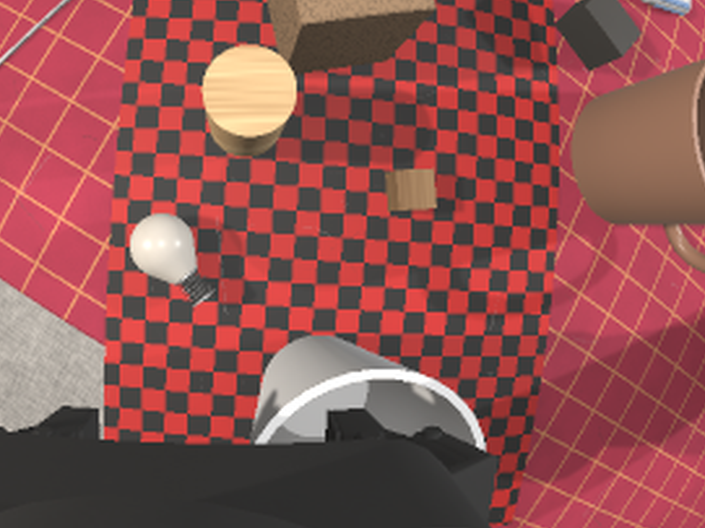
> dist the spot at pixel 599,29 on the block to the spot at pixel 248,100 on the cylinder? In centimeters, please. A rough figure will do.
It comes to 20 cm.
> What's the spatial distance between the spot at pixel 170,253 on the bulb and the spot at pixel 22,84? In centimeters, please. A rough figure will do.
Around 12 cm, point to point.
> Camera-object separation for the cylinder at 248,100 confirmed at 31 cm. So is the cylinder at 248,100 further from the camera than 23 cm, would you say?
Yes.
